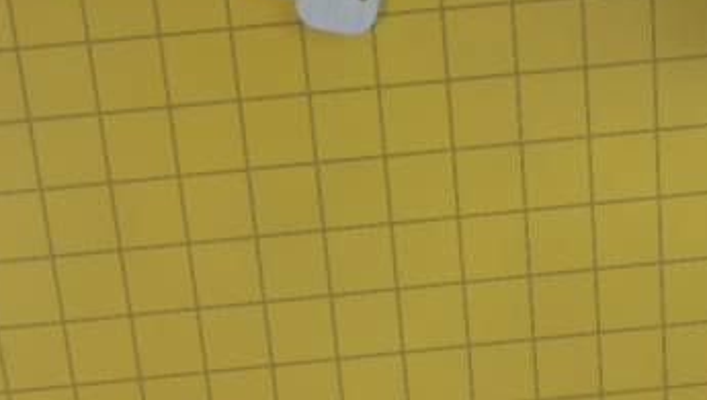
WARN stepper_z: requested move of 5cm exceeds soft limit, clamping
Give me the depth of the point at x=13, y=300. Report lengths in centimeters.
36.4

